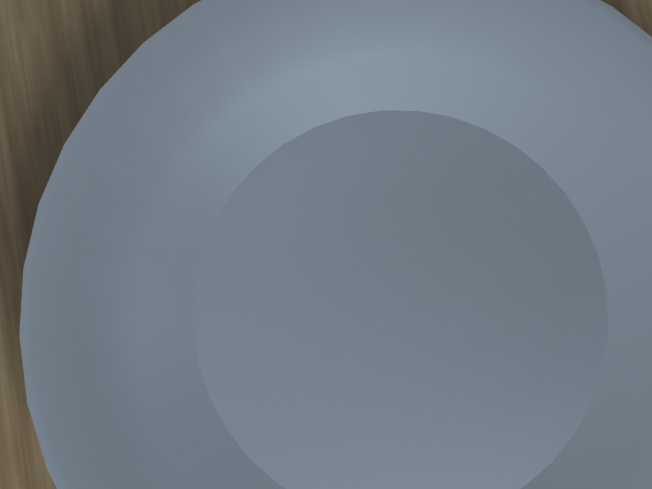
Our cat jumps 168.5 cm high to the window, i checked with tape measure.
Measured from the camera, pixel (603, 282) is 30 cm away.
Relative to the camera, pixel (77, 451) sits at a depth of 27.4 cm.
